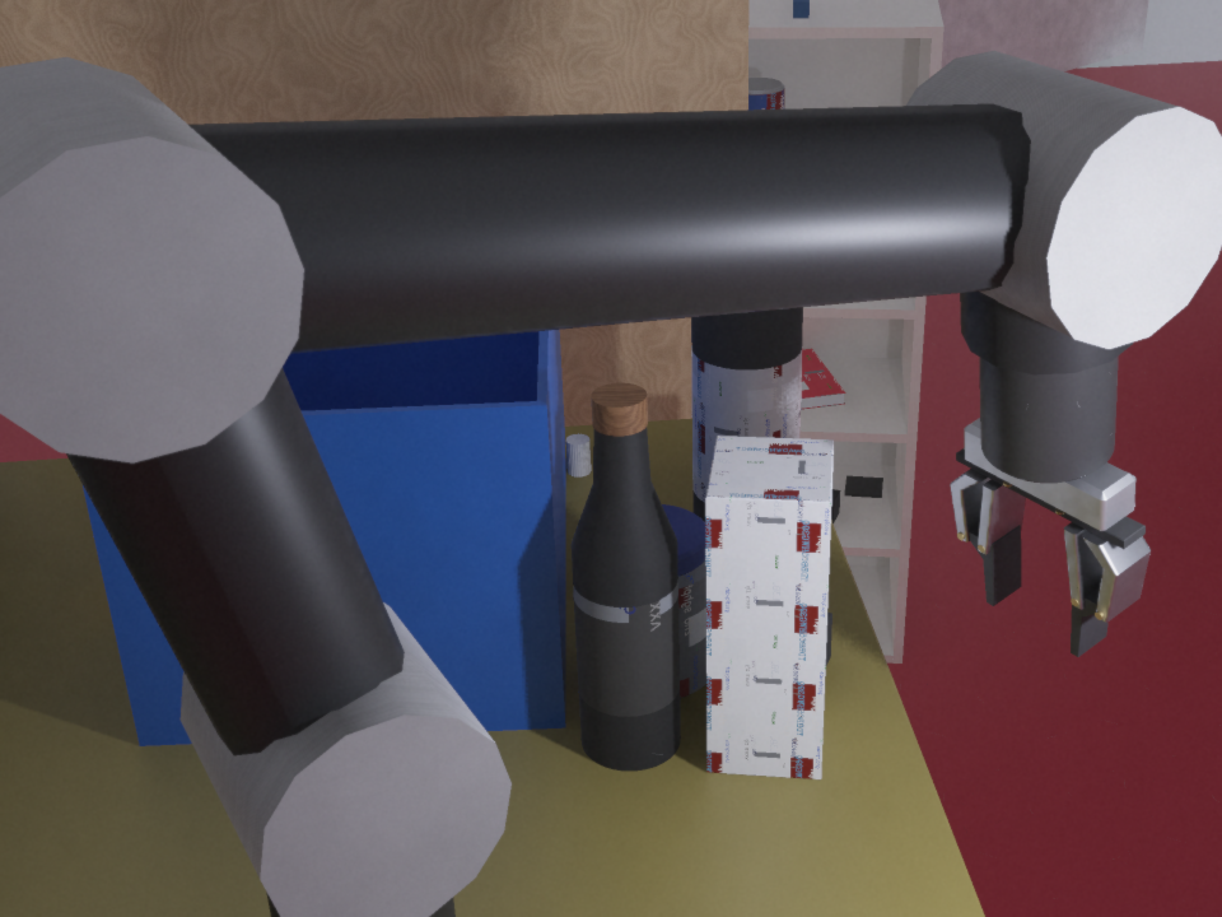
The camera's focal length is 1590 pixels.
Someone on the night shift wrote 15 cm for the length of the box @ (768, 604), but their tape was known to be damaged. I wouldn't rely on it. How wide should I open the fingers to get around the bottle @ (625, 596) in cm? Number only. 5.8
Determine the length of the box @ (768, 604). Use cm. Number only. 19.7
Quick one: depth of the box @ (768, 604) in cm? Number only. 86.6
